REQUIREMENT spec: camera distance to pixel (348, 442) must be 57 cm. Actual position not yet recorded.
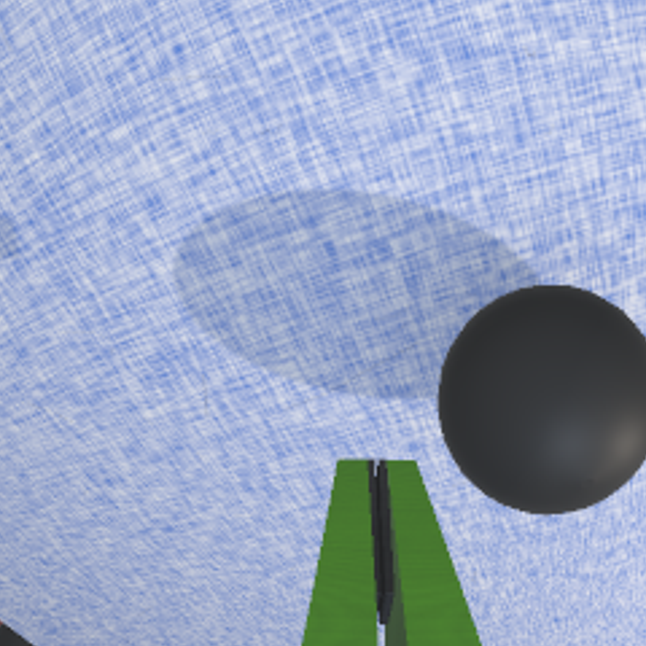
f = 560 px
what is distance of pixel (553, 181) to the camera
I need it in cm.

16.1 centimetres

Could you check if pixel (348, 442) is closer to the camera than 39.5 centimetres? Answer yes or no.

yes

